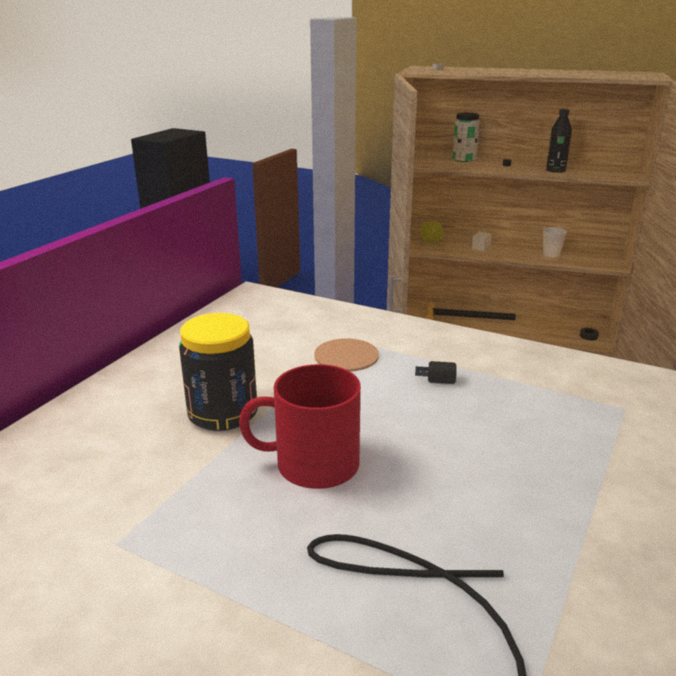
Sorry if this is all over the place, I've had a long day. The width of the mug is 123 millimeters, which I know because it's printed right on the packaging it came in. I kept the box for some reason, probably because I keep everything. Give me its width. No need to estimate: it's 123 millimeters.
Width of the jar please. 80 millimeters
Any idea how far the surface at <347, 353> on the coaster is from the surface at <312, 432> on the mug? I get 288 millimeters.
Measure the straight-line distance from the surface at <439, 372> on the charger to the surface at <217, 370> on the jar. It comes to 285 millimeters.
